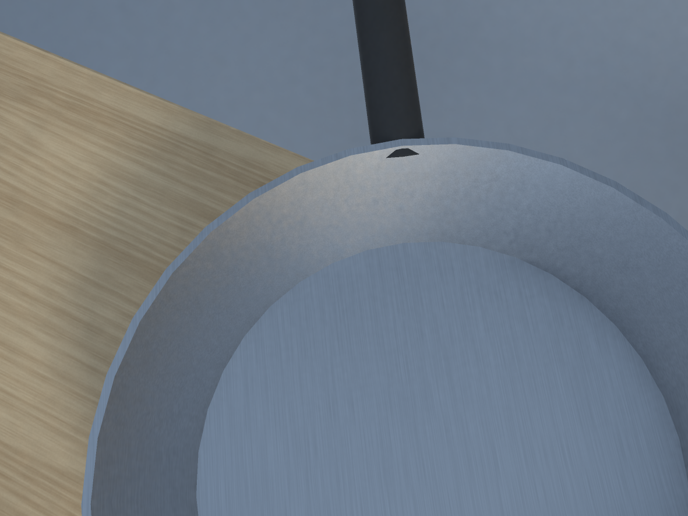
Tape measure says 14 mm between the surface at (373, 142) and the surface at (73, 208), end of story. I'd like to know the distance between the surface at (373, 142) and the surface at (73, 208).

That 14 mm doesn't fit this picture. I'd estimate 14.1 cm.

